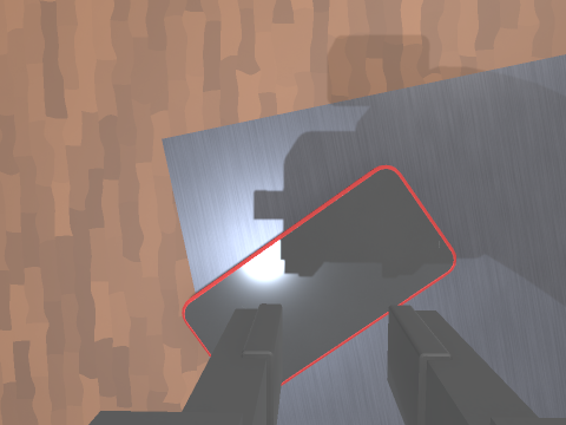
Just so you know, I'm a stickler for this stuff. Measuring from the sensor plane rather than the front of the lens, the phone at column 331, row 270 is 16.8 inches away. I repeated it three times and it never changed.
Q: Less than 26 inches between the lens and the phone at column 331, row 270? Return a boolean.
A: True
